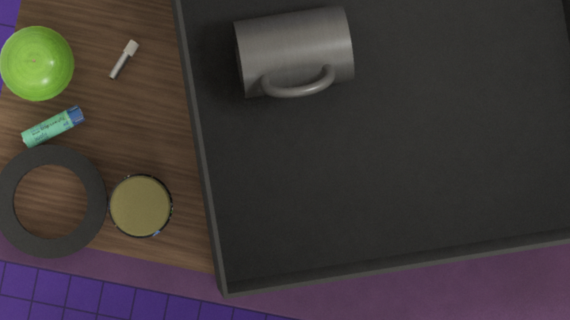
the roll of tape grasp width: 0.11 meters.
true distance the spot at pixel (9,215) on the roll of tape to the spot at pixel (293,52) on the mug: 0.33 meters.
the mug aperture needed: 0.11 meters.
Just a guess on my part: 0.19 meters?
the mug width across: 0.11 meters.
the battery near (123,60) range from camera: 1.91 meters.
